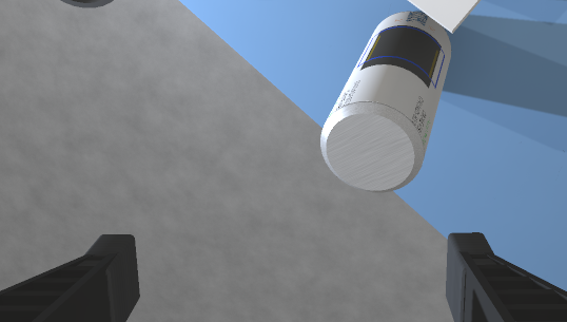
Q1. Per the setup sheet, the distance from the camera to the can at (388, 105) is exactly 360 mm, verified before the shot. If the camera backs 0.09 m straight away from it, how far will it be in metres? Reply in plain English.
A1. That comes to 0.45 m.

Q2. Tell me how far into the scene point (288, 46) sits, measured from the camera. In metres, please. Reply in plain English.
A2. The depth at point (288, 46) is 0.522 m.

